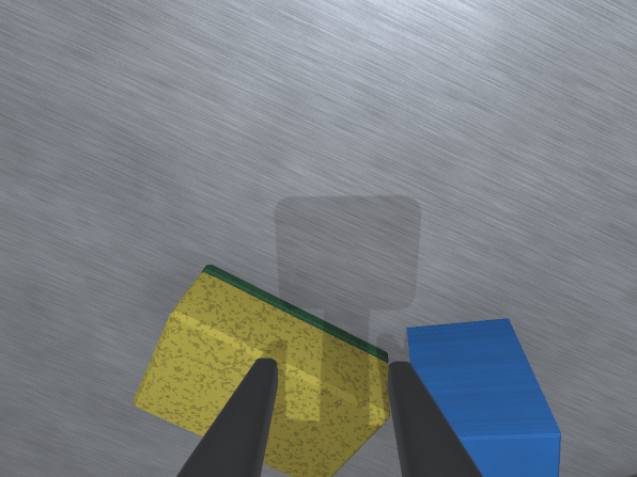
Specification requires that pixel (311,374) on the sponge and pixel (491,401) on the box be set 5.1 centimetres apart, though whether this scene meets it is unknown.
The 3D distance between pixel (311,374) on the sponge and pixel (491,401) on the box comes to 6.6 centimetres.
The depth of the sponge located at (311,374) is 15.7 centimetres.
